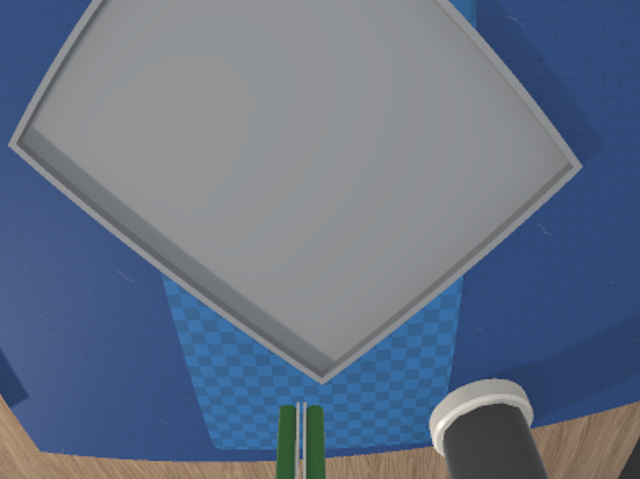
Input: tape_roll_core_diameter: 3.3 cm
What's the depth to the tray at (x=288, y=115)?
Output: About 25.6 cm from the camera.
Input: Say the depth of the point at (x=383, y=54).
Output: I'd estimate 24 cm.
